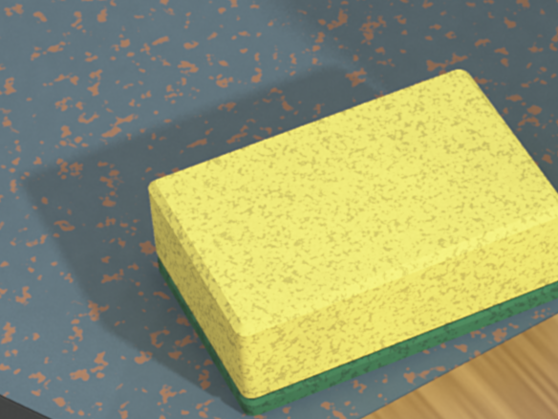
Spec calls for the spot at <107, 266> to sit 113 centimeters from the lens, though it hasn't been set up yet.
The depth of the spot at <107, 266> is 84.4 centimeters.
